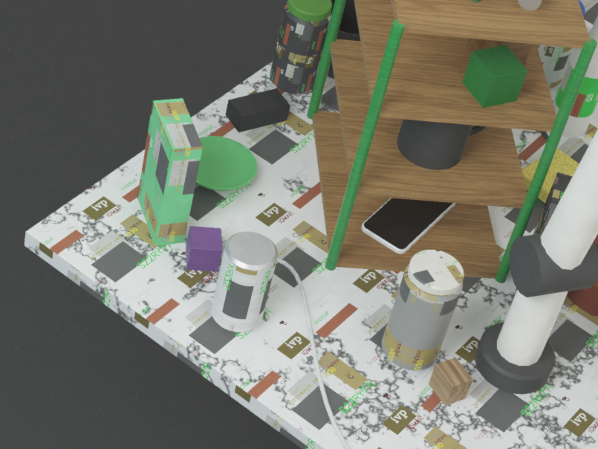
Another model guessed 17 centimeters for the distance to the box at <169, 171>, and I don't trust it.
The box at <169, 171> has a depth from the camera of 217 centimeters.
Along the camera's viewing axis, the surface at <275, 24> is 369 centimeters out.
